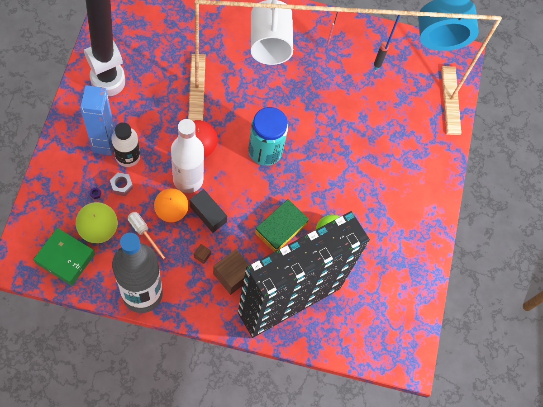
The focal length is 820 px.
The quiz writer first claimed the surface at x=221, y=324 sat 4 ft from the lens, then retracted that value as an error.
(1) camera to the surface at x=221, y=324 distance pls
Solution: roughly 5 ft
